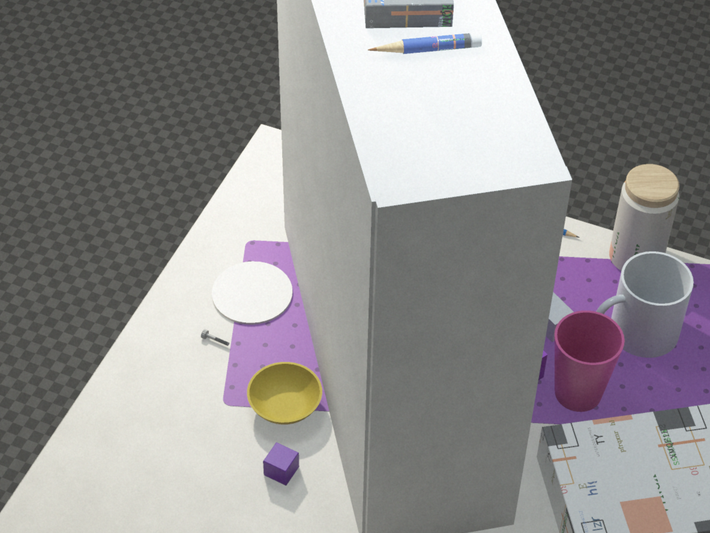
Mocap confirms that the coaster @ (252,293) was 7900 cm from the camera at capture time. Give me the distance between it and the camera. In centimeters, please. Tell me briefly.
About 195 cm, going by the photo. Is 7900 cm a typo?
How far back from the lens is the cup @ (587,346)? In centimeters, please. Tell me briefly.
It's roughly 184 cm from the lens.
